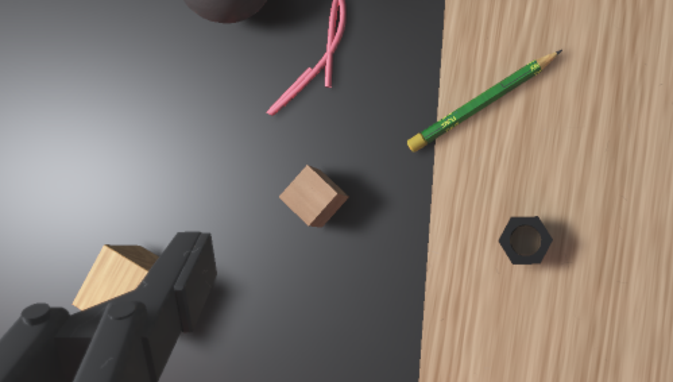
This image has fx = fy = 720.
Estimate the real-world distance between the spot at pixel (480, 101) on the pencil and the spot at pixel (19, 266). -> about 30.9 centimeters
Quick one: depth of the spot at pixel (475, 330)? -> about 39.9 centimeters
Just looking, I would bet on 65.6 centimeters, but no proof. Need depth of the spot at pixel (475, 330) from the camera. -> about 39.9 centimeters
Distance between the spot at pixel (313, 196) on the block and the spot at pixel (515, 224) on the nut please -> about 11.3 centimeters
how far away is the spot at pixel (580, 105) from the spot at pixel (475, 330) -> about 13.9 centimeters
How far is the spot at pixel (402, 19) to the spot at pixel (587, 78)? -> about 11.5 centimeters
